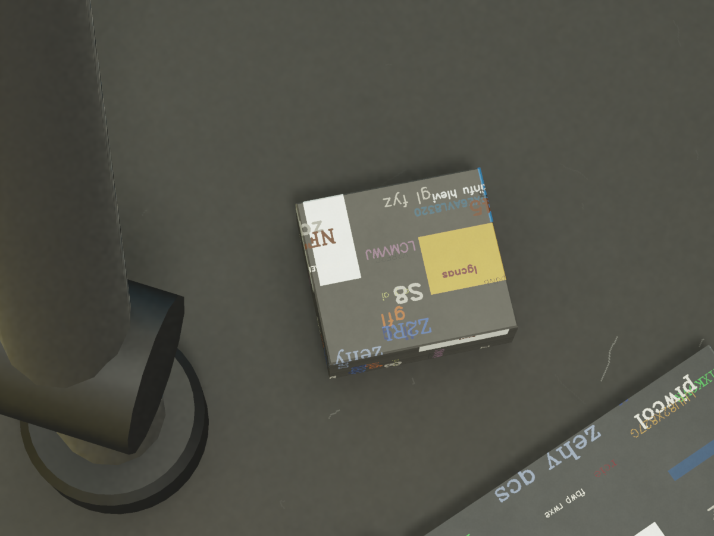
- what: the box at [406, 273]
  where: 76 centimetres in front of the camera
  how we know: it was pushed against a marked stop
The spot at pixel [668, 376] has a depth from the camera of 76 centimetres.
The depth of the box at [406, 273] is 76 centimetres.
